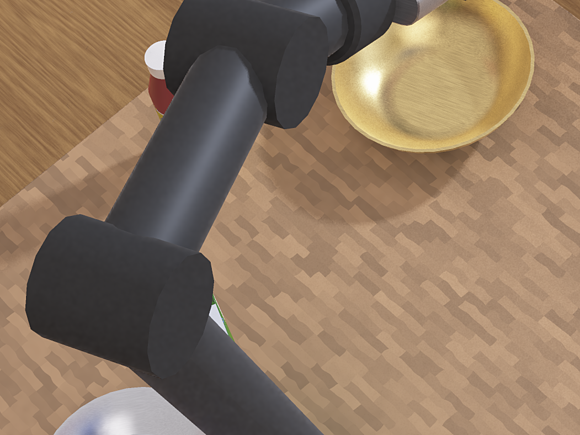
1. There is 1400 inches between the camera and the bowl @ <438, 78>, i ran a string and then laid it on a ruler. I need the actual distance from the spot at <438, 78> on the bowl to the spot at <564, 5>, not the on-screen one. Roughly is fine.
roughly 38 inches
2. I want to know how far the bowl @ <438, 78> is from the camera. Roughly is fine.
It looks closer to 71 inches, so I'd double-check that 1400 inches.
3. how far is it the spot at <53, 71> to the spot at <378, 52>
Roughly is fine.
roughly 43 inches
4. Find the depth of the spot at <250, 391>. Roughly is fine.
roughly 48 inches
